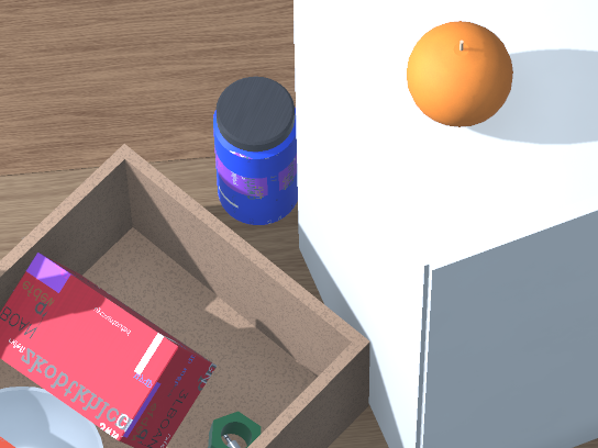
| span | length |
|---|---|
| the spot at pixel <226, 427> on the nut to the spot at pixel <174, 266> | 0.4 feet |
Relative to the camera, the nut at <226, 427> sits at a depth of 6.7 feet.
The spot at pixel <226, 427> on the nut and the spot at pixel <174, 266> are 0.4 feet apart.
